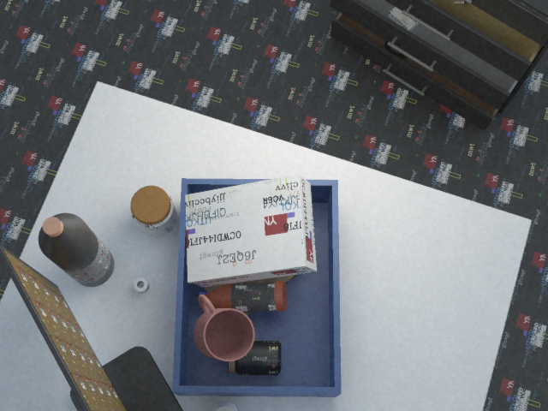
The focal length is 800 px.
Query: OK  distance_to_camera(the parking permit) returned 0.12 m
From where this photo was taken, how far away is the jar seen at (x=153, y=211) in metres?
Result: 1.53 m
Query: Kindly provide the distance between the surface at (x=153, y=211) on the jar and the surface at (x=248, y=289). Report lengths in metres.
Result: 0.24 m
